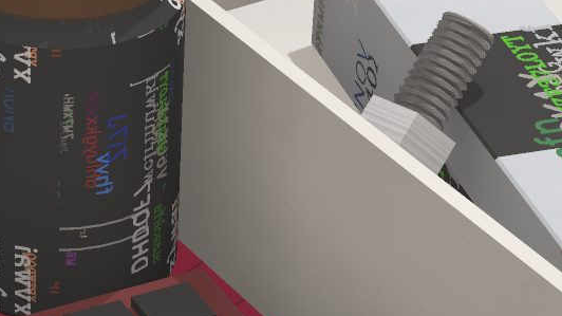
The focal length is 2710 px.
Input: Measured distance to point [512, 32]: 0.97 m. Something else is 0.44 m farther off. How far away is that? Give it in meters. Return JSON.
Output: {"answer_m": 1.41}
